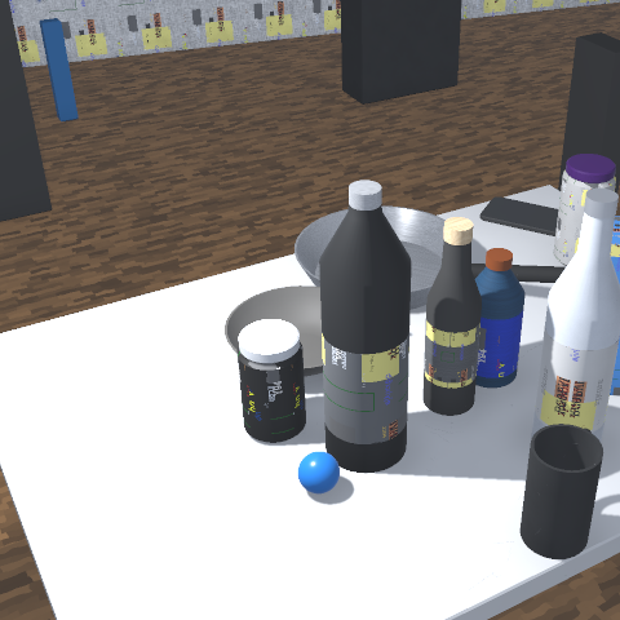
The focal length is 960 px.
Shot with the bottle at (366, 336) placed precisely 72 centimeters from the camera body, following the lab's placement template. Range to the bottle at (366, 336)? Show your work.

Distance: about 72.0 cm (as stated)
So the depth is 72.0 cm.
